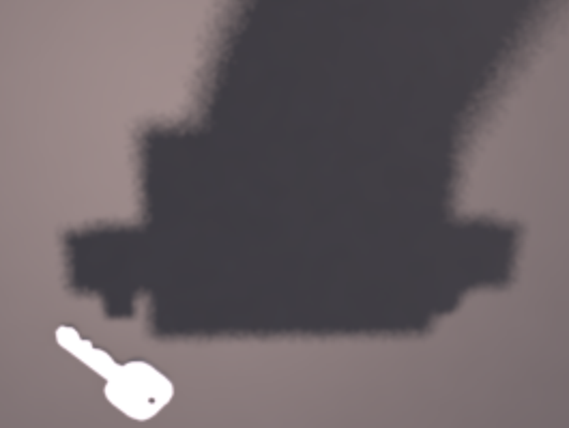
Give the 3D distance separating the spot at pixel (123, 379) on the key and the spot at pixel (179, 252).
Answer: roughly 5.2 cm
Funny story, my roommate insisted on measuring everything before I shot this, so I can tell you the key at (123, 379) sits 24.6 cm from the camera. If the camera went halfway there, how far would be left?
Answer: 12.3 cm
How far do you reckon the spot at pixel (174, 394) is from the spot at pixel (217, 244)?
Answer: roughly 5.9 cm
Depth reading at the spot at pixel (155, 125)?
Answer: roughly 22.2 cm
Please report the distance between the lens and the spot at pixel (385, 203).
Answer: roughly 23.6 cm
